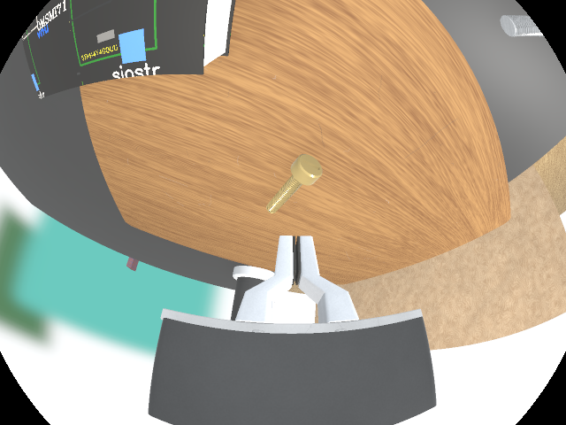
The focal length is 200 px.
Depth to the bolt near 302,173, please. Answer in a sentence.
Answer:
Its depth is about 12 centimeters.
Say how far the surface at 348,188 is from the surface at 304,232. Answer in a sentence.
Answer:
It's about 9 centimeters.
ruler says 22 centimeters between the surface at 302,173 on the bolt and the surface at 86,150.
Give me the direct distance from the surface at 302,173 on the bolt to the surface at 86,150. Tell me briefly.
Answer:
Straight line: 22 centimeters.
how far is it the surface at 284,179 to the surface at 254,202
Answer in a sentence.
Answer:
It comes to 4 centimeters.
